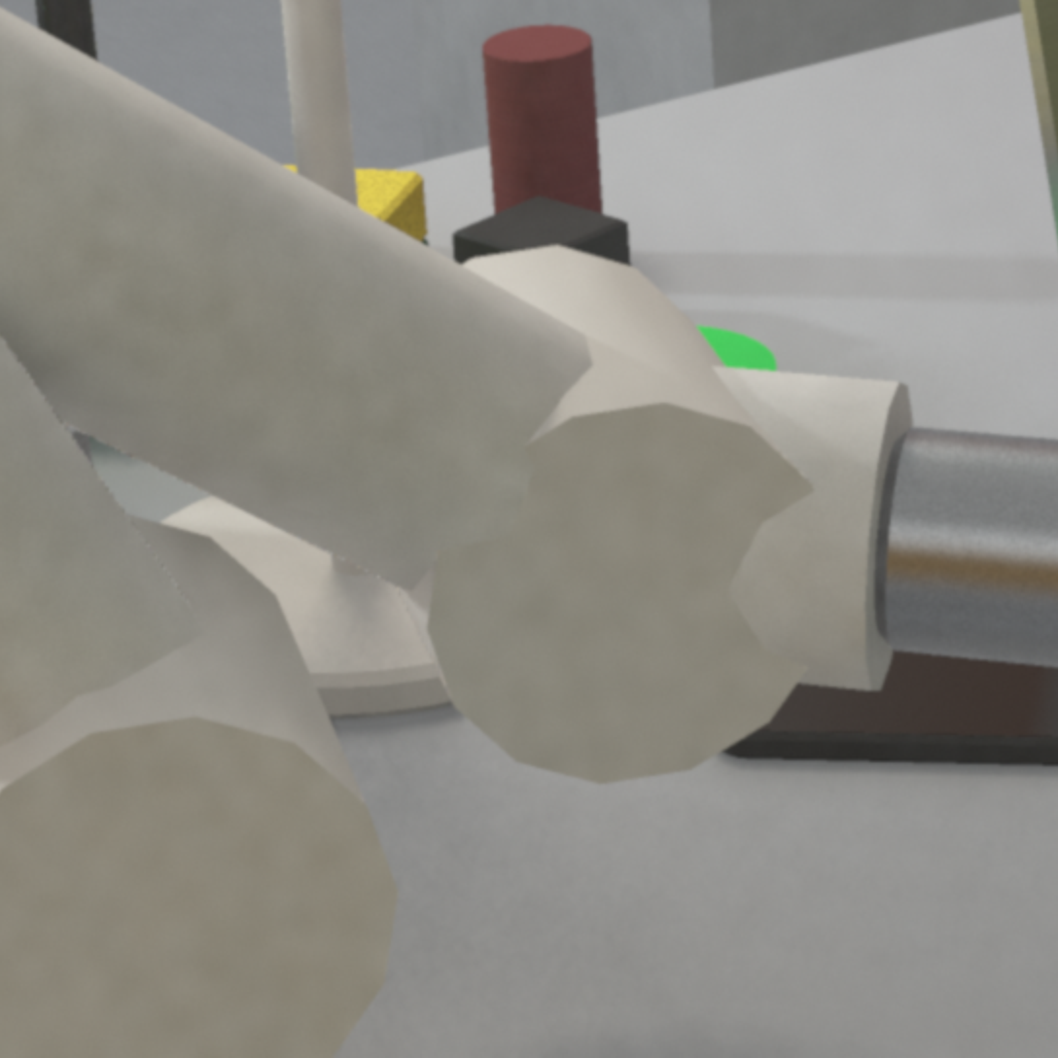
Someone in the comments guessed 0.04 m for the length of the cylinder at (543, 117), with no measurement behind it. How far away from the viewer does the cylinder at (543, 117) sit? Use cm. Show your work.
True size ≈ 5.6 cm
Opposite edges: (536, 25), (546, 196)
Size in the image = √((546 - 536)² + (196 - 25)²) = 171 px
Focal length ≈ 4590 px
Distance from the camera = focal length · true size / size in the image = 4590 · 5.6 / 171 = 150.3 cm
